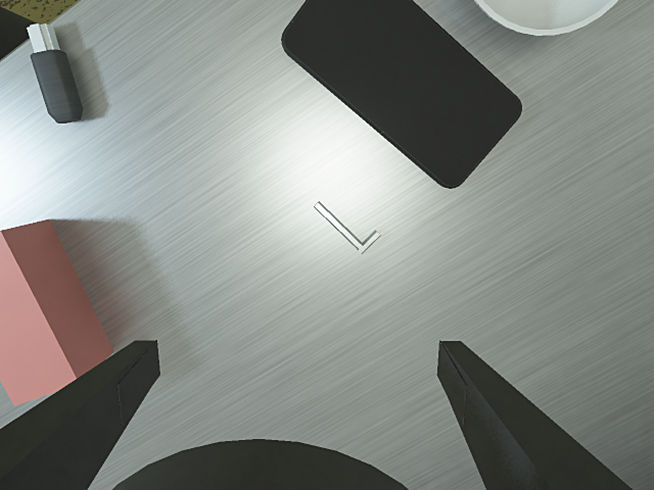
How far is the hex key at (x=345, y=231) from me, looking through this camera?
28 cm.

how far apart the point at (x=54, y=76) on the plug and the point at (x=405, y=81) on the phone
20 cm.

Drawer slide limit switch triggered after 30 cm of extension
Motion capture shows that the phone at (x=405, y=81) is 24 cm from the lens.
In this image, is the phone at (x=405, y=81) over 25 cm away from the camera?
No.

